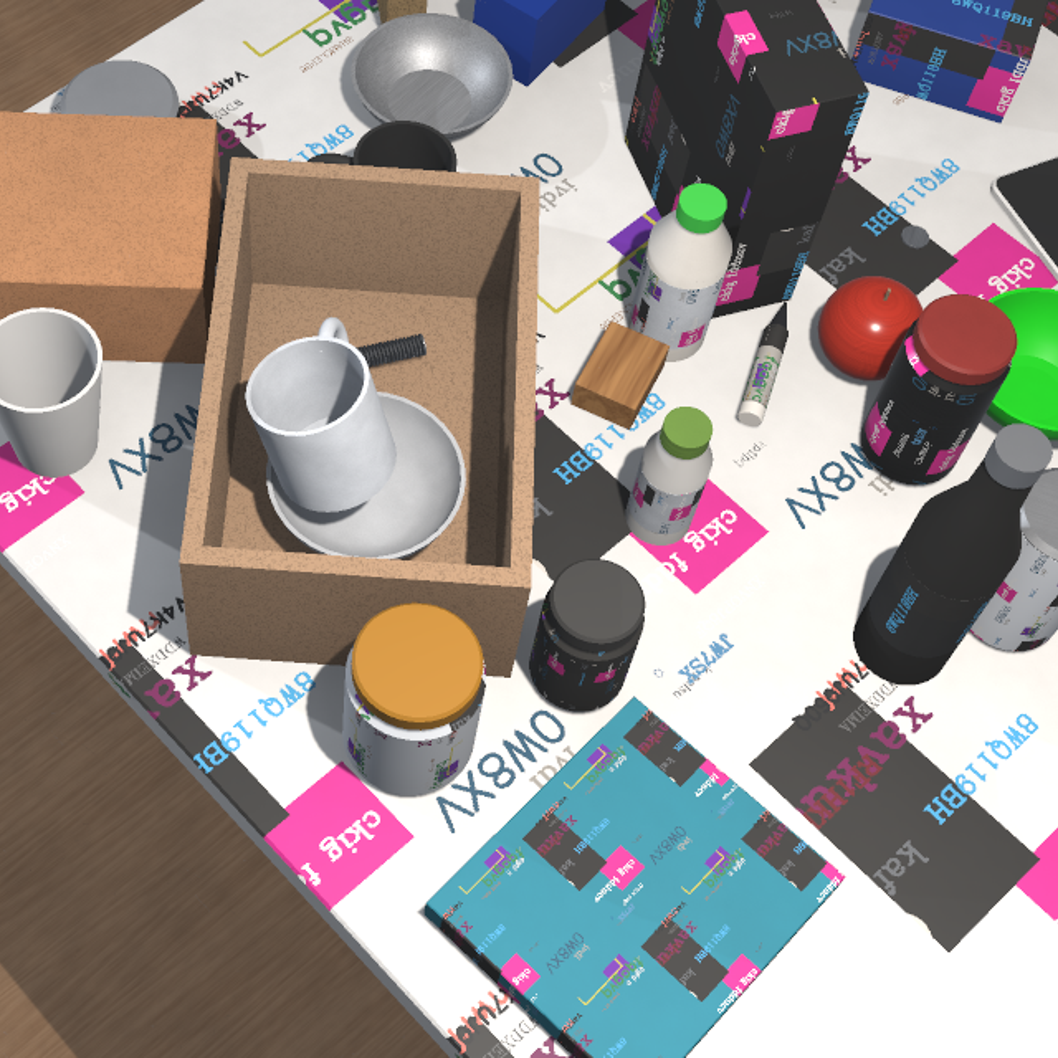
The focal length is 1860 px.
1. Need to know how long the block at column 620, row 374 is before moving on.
Around 2.5 in long.
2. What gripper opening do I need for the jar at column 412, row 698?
I'd estimate 3 in.
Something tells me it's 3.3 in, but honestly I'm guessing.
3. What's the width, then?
Approximately 3 in.
